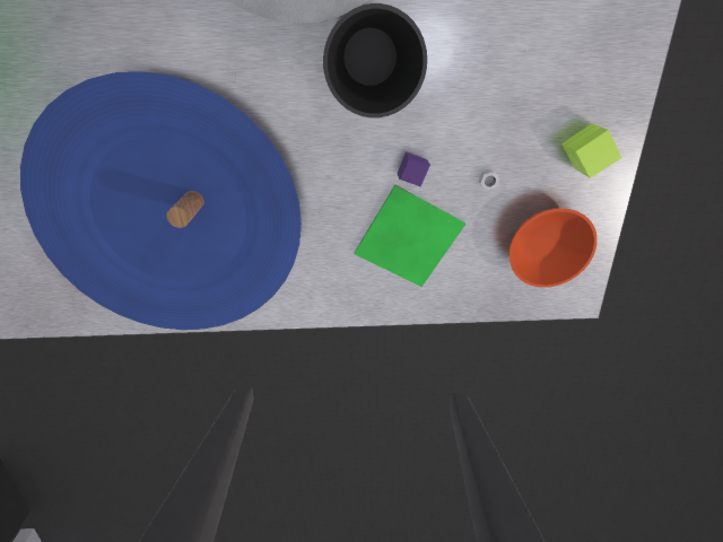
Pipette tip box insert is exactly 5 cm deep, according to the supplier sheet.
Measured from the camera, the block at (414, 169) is 41 cm away.
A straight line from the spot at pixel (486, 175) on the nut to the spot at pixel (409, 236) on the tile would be 9 cm long.
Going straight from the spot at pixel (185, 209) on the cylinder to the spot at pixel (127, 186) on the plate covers 8 cm.
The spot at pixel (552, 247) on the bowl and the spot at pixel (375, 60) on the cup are 26 cm apart.
